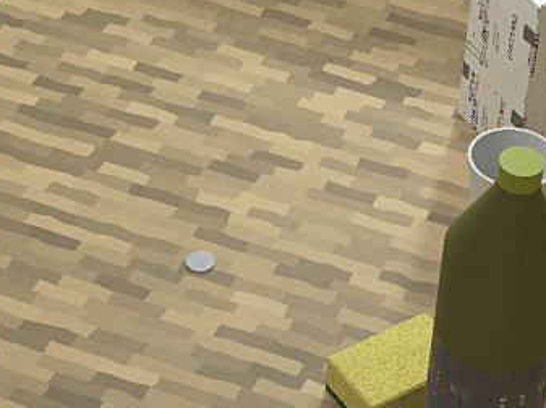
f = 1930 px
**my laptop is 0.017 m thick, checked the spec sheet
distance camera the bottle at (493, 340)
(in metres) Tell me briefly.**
That's 1.32 metres.

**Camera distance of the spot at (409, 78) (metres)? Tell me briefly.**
It's roughly 1.82 metres from the lens.

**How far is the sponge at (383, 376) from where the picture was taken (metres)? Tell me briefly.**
About 1.49 metres.

